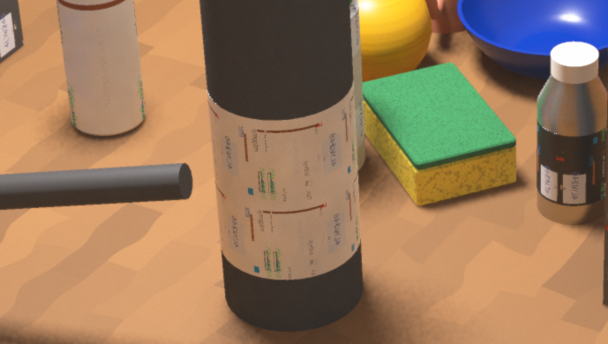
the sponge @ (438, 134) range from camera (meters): 1.58
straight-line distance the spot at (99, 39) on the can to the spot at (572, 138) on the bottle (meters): 0.34
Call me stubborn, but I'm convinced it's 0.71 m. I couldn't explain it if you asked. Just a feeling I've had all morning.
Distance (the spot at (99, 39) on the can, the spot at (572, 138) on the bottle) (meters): 0.34
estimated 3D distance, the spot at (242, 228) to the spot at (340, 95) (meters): 0.11
